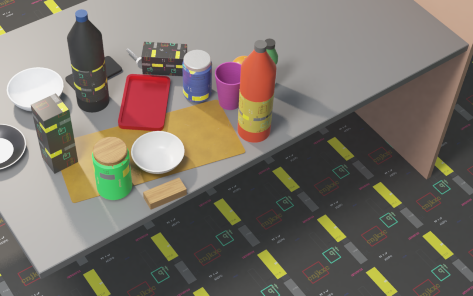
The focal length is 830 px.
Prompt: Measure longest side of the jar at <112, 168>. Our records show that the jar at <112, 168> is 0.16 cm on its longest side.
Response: I think there's been a mix-up: it looks like 0.16 meters, not 0.16 cm.

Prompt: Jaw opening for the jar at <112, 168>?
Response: My estimate is 0.09 meters.

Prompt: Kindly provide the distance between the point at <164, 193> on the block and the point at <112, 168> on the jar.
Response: roughly 0.16 meters

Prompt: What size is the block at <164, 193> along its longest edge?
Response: About 0.1 meters, I think.

